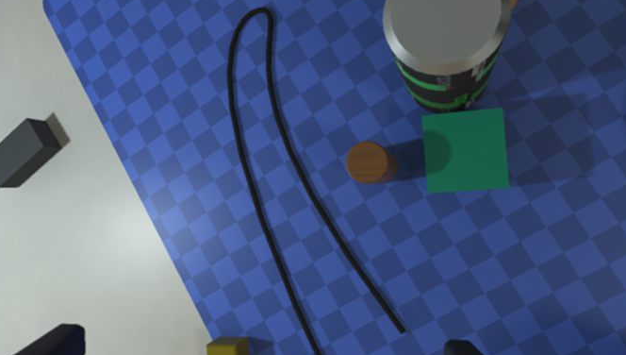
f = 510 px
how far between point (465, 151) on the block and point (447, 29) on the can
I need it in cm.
about 10.8 centimetres

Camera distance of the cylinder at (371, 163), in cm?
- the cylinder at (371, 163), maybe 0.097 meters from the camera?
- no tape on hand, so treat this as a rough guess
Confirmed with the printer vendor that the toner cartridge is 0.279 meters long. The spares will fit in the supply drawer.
about 29.6 centimetres

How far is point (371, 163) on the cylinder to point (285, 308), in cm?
about 13.9 centimetres

